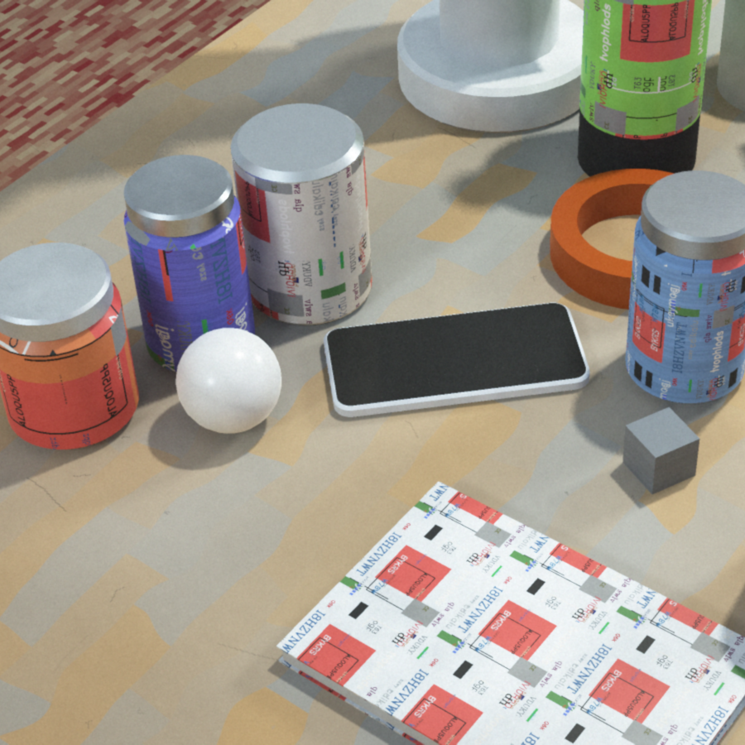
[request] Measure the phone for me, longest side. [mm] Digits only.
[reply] 143
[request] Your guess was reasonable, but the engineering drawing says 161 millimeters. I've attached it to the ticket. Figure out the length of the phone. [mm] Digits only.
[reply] 161
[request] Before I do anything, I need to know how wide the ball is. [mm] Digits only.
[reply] 62
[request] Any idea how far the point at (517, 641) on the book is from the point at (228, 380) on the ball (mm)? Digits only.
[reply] 236
